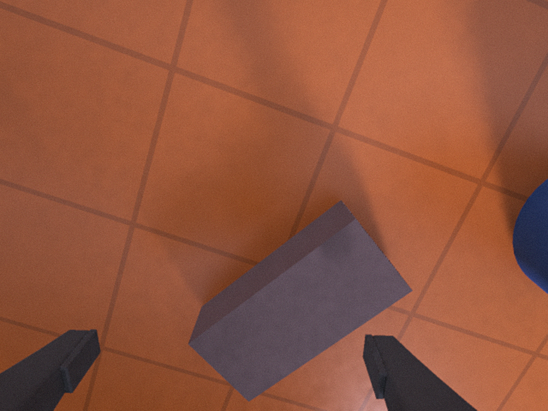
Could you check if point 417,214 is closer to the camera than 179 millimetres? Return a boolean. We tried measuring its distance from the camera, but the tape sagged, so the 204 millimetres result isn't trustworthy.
true
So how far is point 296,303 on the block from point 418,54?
roughly 91 millimetres
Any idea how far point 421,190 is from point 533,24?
~62 millimetres
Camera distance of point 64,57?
It's roughly 112 millimetres from the lens.
